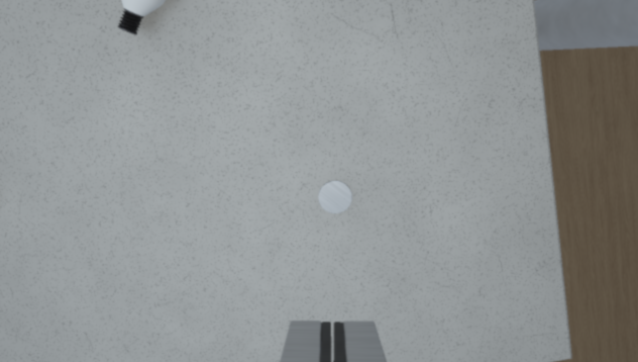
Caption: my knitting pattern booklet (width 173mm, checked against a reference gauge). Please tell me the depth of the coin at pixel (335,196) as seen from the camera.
312mm

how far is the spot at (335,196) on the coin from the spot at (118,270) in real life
162mm

